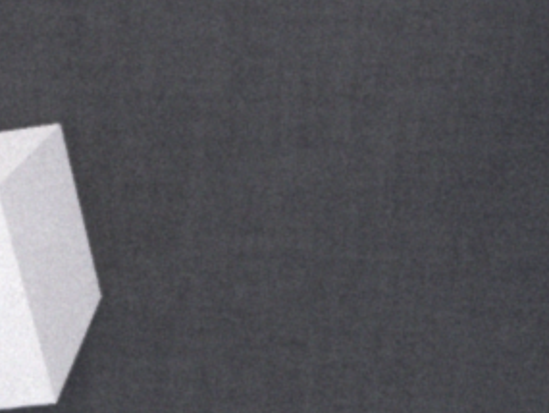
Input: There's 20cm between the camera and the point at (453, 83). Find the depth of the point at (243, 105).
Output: The depth is 20.1cm.
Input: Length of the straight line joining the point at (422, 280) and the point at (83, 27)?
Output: 11.8cm
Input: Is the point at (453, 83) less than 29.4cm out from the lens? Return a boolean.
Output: true
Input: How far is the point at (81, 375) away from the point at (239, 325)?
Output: Straight line: 5.2cm.
